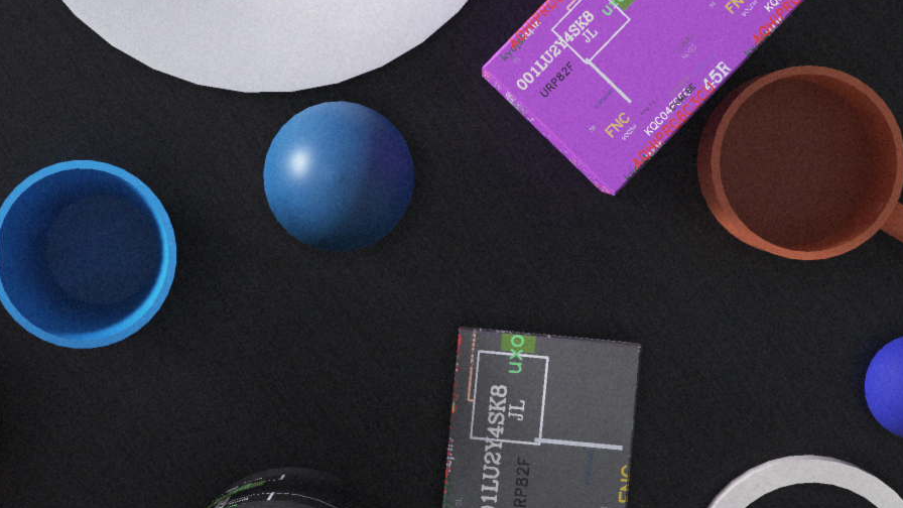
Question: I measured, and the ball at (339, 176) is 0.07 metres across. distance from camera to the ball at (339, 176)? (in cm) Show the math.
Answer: Physical size = 7.0 cm (from the question)
Opposite edges: (269, 148), (408, 204)
Size in the image = sqrt((408 - 269)^2 + (204 - 148)^2) = 150 px
Focal length ≈ 4210 px
Depth = focal length * physical size / size in the image = 4210 * 7.0 / 150 = 196.5 cm
